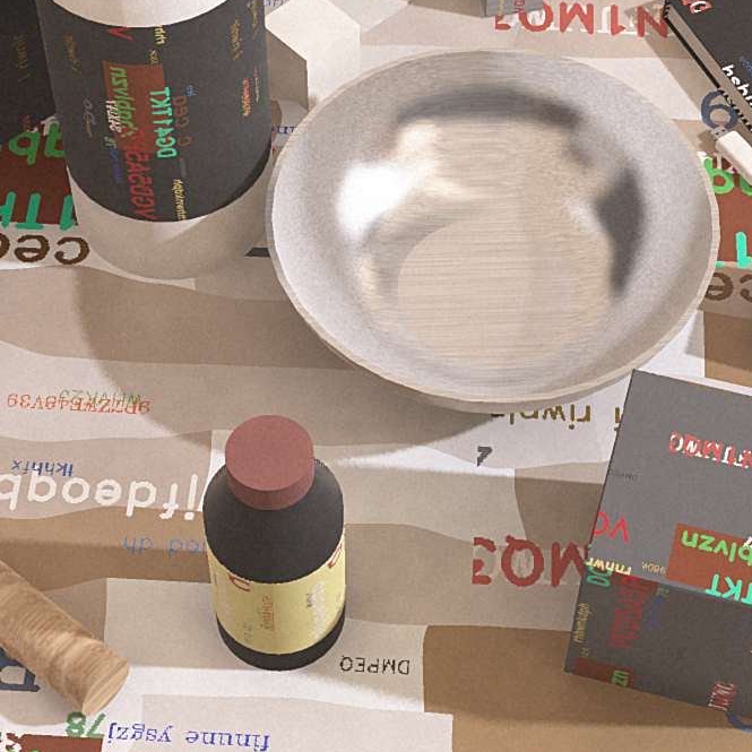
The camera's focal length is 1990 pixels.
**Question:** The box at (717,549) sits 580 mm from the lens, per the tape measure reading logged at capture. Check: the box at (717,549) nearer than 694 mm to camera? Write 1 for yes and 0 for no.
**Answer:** 1

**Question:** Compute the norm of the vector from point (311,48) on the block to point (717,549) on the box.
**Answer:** 270 mm

